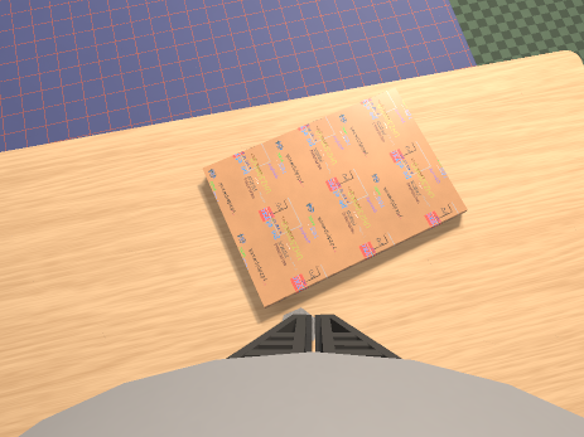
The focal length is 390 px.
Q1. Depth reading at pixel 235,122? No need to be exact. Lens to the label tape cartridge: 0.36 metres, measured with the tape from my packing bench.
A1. Around 0.44 metres.

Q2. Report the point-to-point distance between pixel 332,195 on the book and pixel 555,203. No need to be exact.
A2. Around 0.24 metres.

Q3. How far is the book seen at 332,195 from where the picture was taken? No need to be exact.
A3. Around 0.4 metres.

